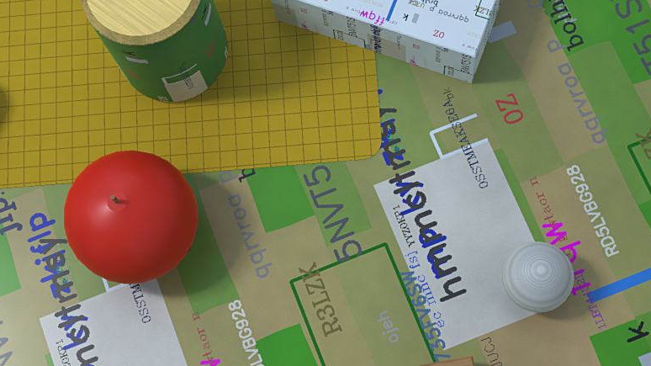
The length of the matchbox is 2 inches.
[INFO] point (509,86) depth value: 31.3 inches
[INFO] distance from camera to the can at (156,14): 27.7 inches
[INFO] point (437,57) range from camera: 30.4 inches
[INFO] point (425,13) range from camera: 29.9 inches
